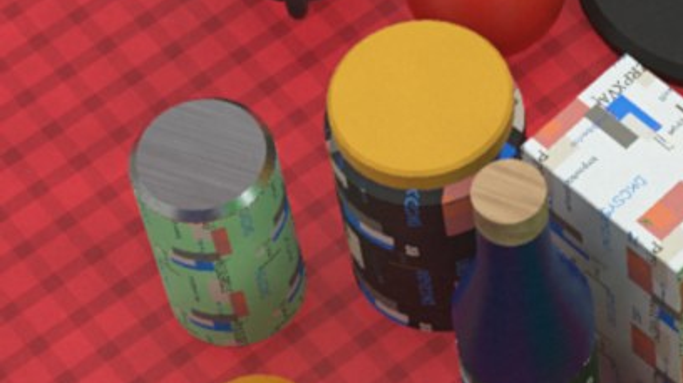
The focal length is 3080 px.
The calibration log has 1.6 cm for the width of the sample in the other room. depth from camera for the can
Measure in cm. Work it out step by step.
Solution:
Physical size ≈ 6.5 cm
Endpoints: (149, 239), (288, 204)
Apparent size = √((288 - 149)² + (239 - 204)²) = 143 px
Depth = focal length × physical size / apparent size = 3080 × 6.5 / 143 = 140.0 cm
